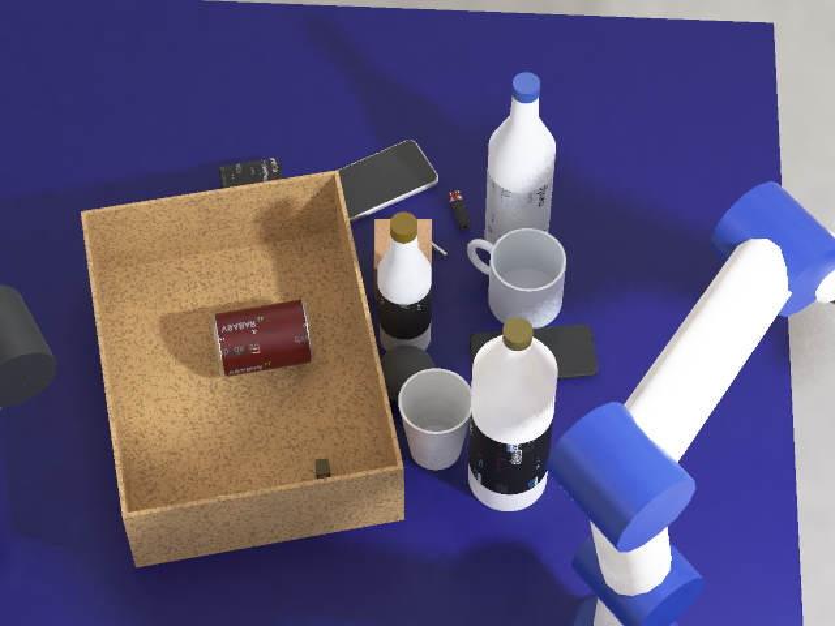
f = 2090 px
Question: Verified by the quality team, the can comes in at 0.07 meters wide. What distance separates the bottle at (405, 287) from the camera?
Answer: Depth: 2.27 meters.

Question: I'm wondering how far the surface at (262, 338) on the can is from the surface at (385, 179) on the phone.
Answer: 0.3 meters

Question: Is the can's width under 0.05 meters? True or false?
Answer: false

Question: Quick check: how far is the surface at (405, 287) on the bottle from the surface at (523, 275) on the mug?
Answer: I get 0.22 meters.

